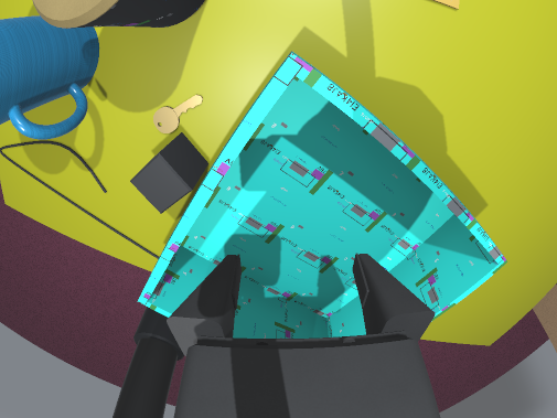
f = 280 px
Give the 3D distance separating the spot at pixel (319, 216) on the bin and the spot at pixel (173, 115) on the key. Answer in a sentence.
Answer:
I get 16 cm.
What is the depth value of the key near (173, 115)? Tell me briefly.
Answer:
21 cm or so.
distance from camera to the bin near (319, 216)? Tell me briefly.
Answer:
26 cm or so.
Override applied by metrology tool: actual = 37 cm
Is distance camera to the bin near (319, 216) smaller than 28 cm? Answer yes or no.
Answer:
No.
